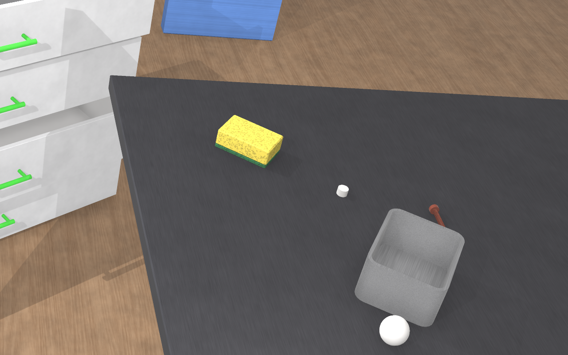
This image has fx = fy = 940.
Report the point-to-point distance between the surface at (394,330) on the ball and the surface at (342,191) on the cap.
Around 32 cm, point to point.
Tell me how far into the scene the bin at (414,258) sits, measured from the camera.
Depth: 139 cm.
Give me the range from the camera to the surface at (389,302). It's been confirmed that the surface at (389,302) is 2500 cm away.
About 128 cm, going by the photo. Is 2500 cm a typo?
